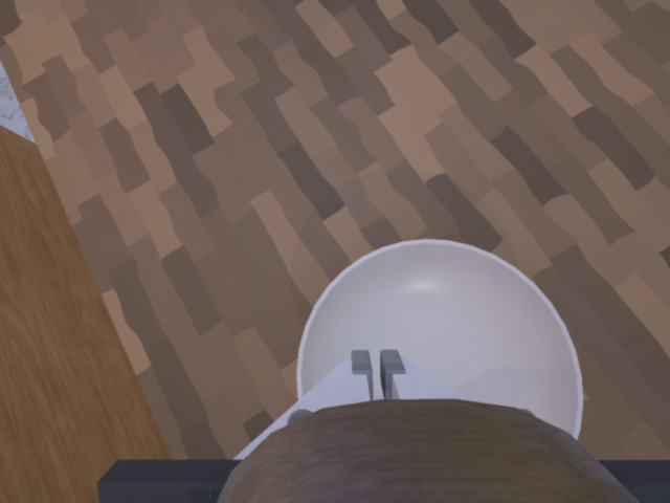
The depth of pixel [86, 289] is 73.4 cm.
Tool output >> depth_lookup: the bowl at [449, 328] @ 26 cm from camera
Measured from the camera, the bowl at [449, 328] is 26 cm away.
